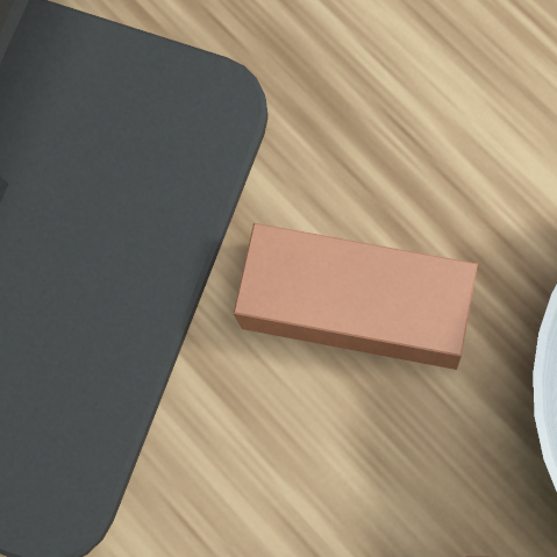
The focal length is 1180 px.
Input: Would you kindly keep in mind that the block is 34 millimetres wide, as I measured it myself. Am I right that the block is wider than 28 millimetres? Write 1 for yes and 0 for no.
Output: 1
